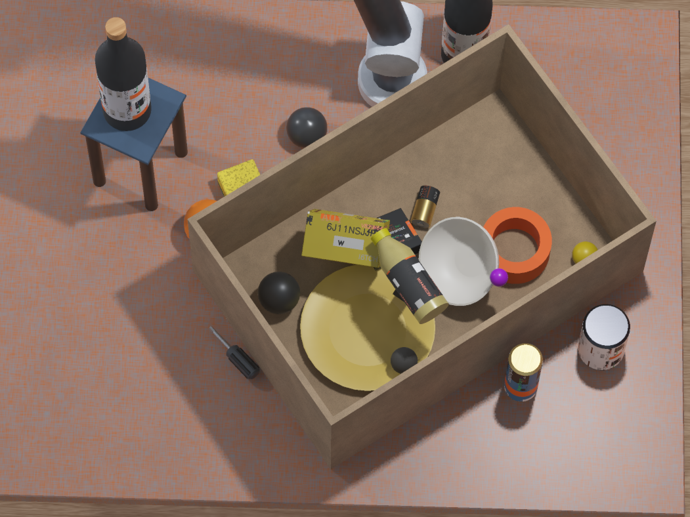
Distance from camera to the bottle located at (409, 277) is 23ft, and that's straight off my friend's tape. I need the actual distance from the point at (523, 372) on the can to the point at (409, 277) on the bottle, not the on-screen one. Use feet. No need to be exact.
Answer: About 1ft
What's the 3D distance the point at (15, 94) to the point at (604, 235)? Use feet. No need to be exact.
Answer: About 5ft
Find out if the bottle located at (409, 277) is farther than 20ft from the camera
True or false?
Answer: True
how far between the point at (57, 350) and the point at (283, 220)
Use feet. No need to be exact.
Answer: About 2ft
